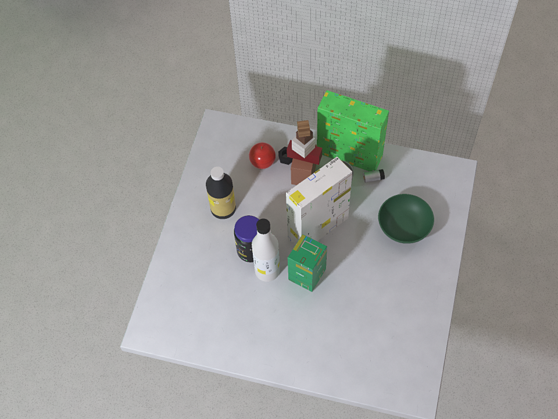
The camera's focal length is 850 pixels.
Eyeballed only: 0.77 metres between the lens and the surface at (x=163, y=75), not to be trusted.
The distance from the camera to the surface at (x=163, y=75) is 3.31 metres.
